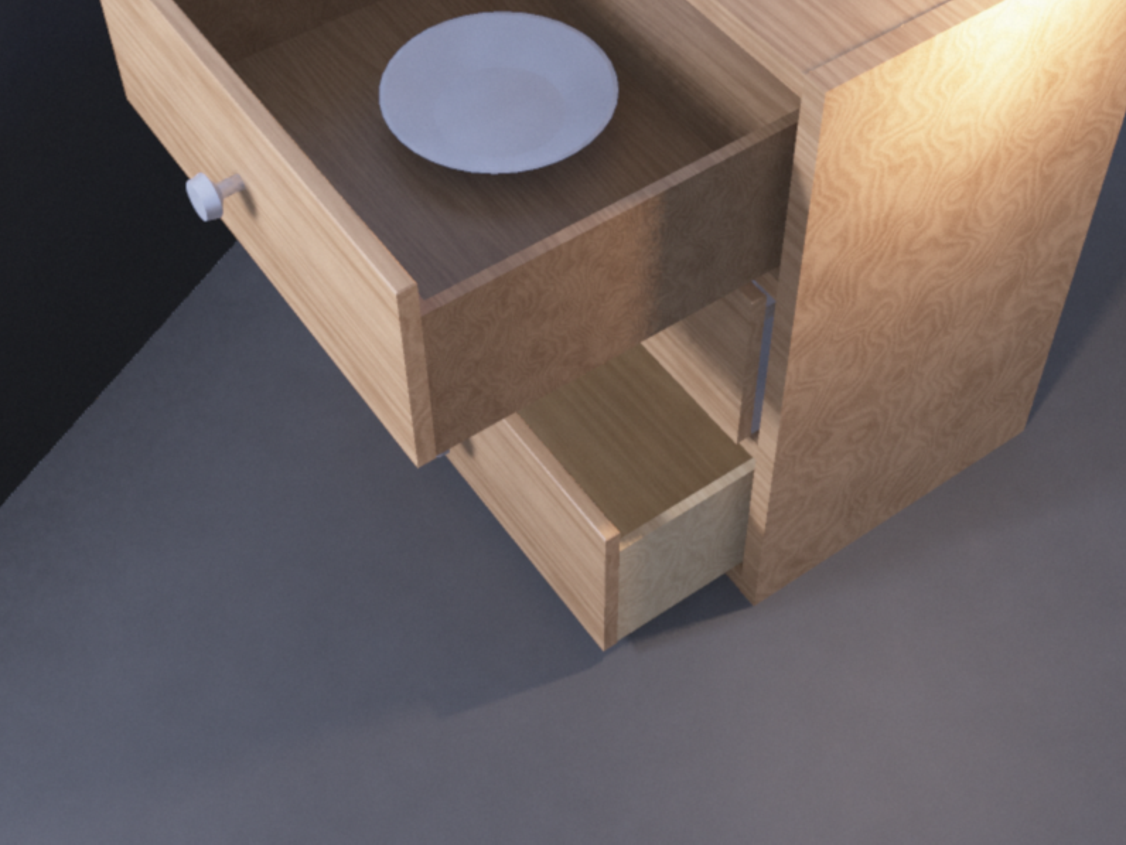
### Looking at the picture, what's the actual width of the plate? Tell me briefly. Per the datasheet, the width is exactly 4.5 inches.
It's 4.5 inches, as stated.

